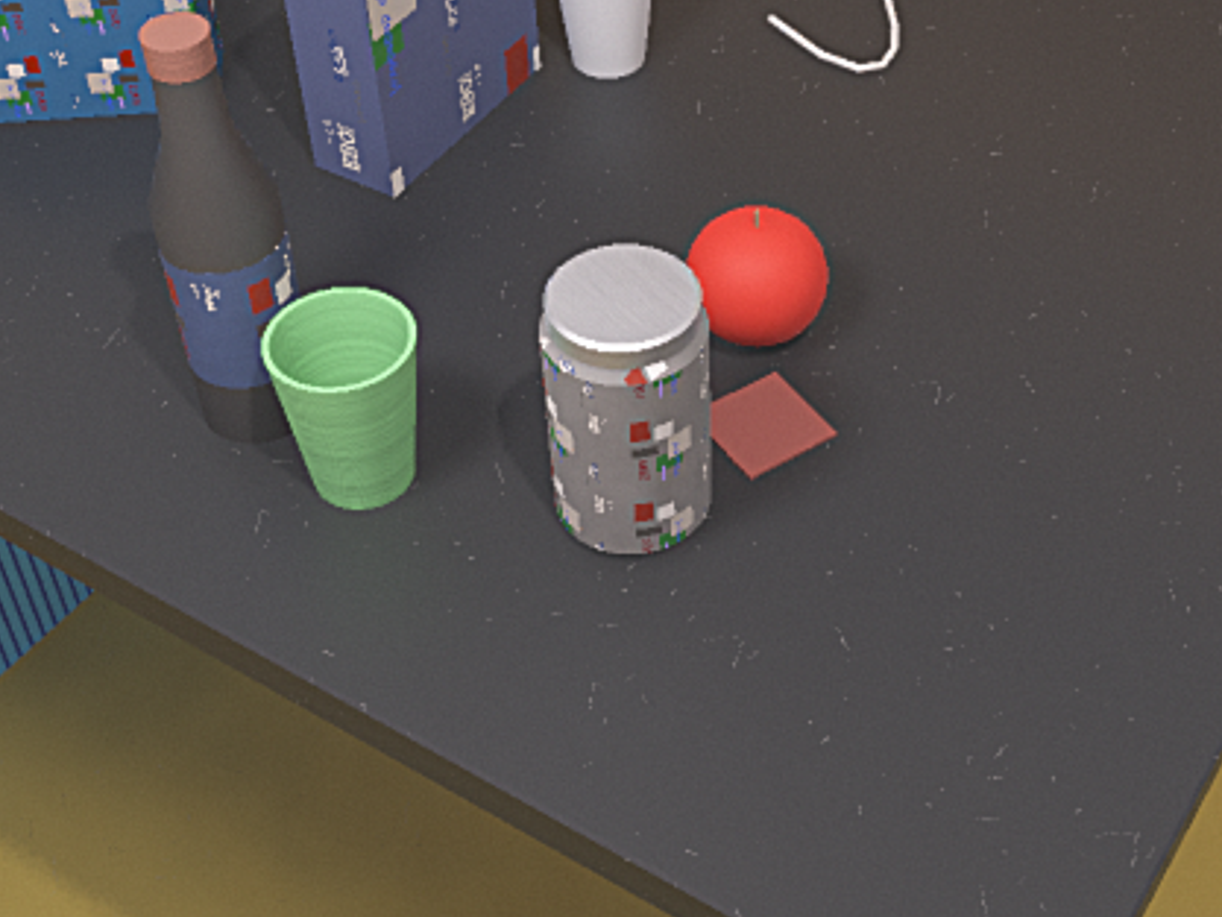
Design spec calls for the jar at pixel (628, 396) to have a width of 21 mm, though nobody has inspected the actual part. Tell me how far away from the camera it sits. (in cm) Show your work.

True size ≈ 7.3 cm
Edges: (547, 400), (708, 396)
Apparent size = √((708 - 547)² + (400 - 396)²) = 161 px
Focal length ≈ 1960 px
Depth = focal length × true size / apparent size = 1960 × 7.3 / 161 = 88.9 cm
